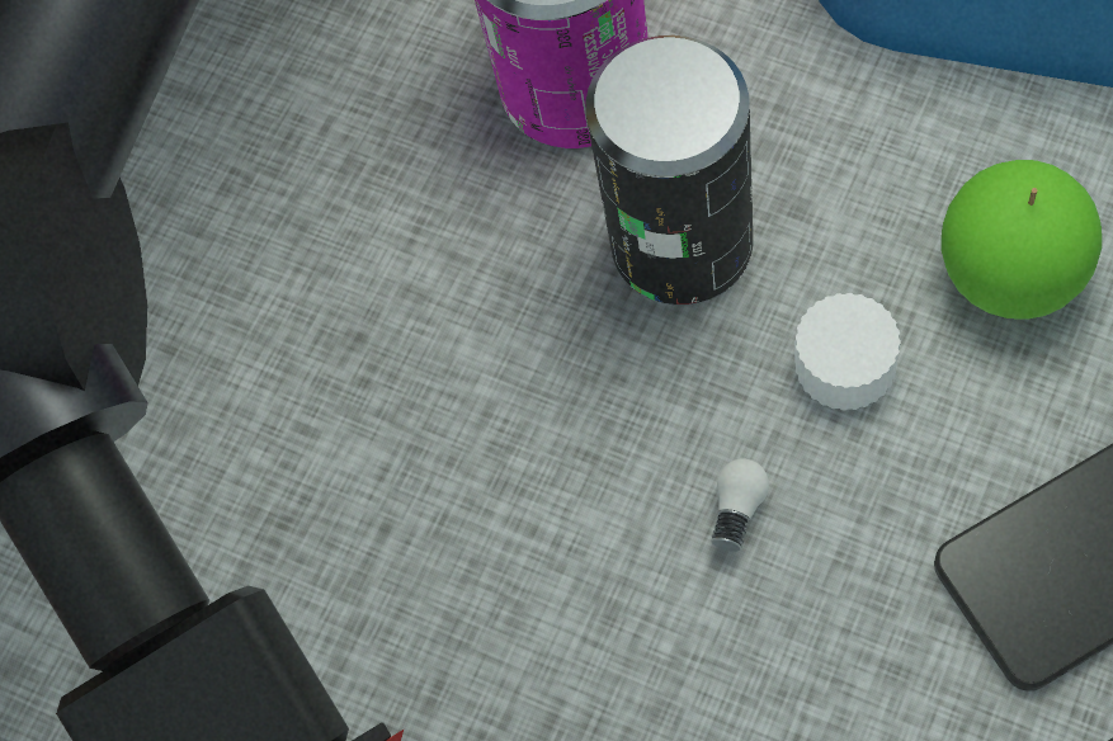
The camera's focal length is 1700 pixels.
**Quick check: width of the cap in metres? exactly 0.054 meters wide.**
0.054 meters

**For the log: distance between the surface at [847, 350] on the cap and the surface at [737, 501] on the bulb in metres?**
0.101 meters

